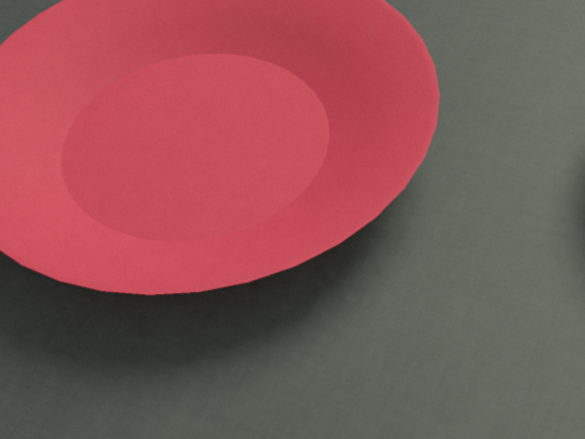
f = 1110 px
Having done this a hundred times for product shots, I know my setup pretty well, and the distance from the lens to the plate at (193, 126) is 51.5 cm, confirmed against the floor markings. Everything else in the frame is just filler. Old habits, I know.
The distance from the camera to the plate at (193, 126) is 51.5 cm.
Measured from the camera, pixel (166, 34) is 55.5 cm away.
